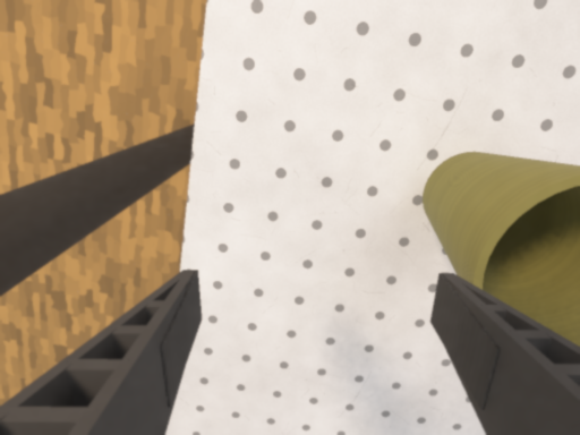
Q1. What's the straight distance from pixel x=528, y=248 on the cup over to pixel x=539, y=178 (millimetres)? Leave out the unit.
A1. 73

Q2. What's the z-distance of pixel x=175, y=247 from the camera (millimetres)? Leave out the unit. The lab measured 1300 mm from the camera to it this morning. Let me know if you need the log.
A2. 1300

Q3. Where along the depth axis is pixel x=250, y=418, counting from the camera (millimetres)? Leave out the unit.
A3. 268

